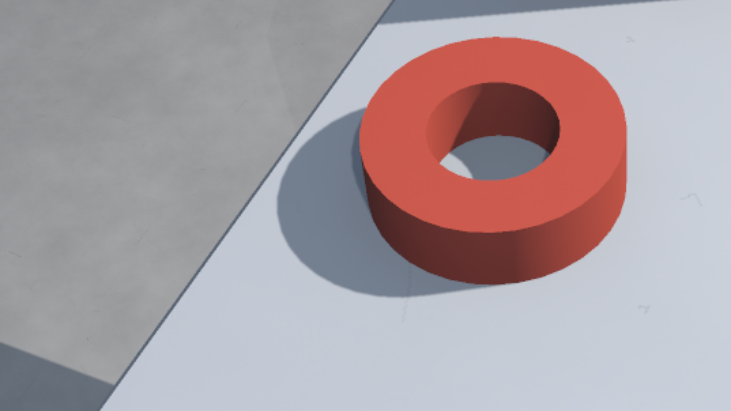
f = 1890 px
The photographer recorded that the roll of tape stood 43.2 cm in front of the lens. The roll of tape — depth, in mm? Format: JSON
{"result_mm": 432}
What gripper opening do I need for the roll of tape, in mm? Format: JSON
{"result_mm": 62}
